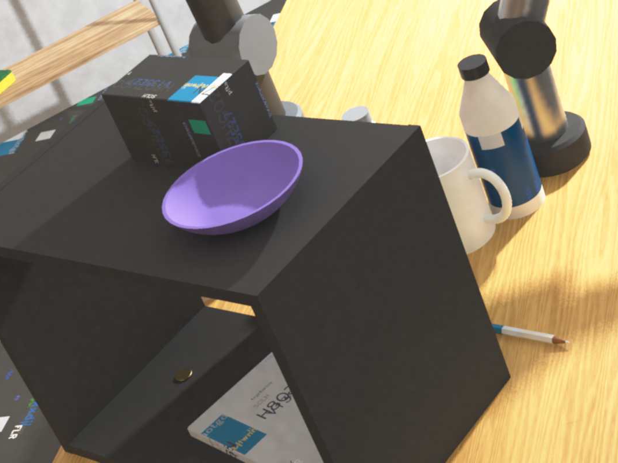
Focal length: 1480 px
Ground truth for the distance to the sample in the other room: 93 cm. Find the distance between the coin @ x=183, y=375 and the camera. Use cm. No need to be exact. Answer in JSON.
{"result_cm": 149}
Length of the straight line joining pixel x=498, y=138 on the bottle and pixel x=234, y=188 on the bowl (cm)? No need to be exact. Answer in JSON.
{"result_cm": 38}
